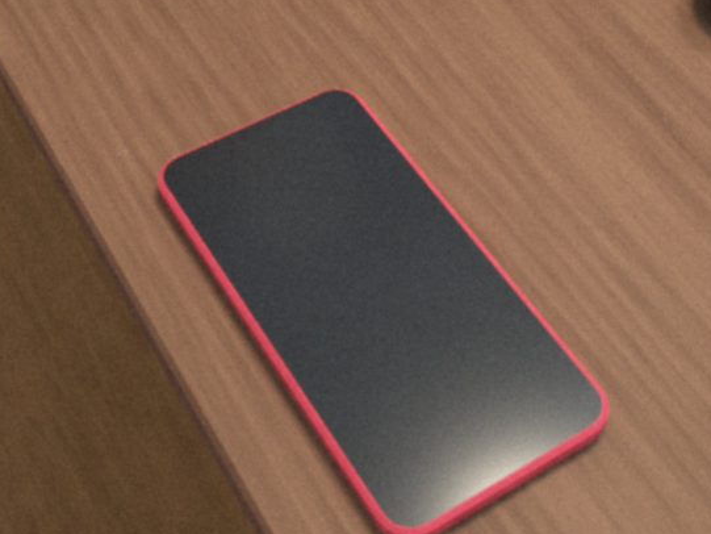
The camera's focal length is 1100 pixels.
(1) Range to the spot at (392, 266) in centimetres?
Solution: 34.9
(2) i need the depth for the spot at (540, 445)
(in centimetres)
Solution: 30.9
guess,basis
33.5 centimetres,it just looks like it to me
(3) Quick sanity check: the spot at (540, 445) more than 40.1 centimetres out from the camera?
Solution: No
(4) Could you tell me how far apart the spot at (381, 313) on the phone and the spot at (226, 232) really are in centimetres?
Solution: 5.9
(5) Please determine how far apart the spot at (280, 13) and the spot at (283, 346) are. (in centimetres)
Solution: 15.5
